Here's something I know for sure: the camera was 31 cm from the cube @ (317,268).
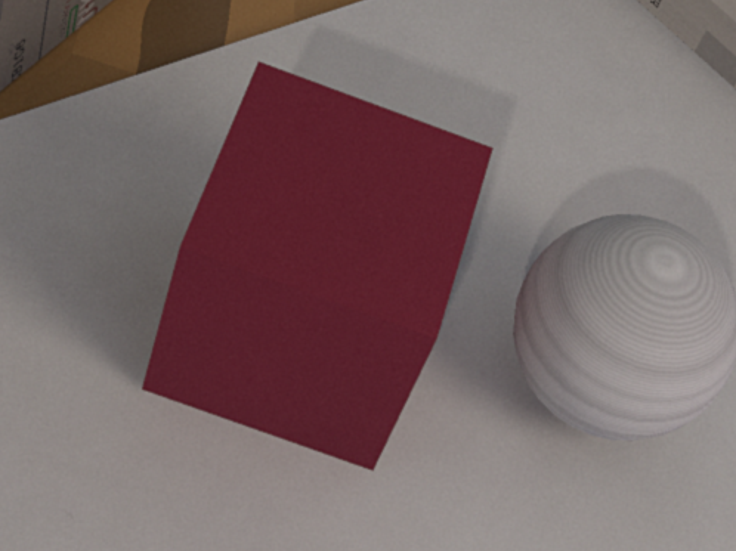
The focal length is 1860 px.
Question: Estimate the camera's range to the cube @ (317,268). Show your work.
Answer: Distance = 31.0 cm, as given
Answer: 31.0 cm
